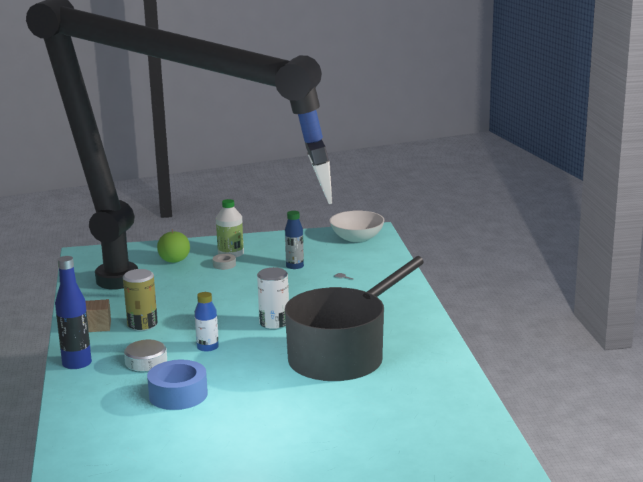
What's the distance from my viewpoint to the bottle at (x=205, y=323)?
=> It's 7.7 ft away.
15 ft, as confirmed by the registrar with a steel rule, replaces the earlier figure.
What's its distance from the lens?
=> That's 15 ft.
